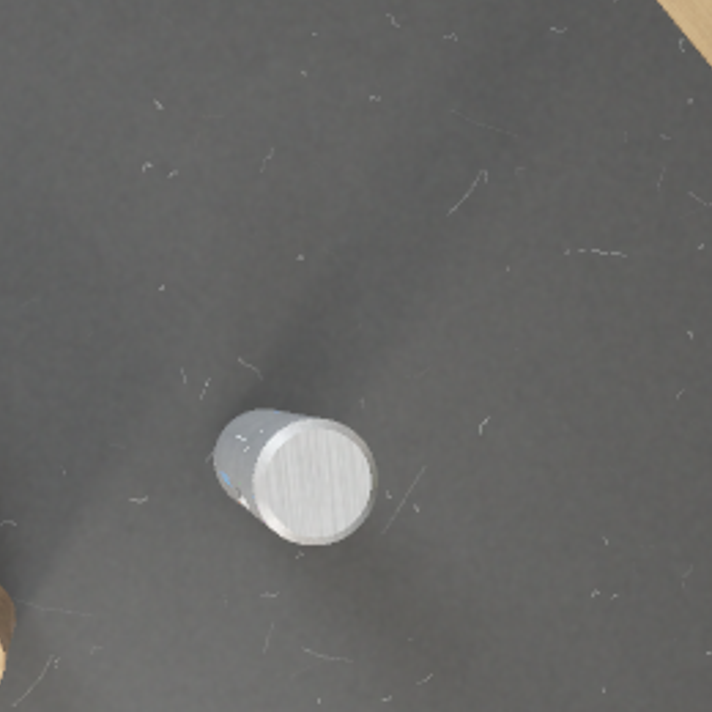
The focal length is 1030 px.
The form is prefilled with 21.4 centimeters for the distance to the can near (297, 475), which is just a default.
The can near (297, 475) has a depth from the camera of 41.9 centimeters.
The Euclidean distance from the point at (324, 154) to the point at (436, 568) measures 23.5 centimeters.
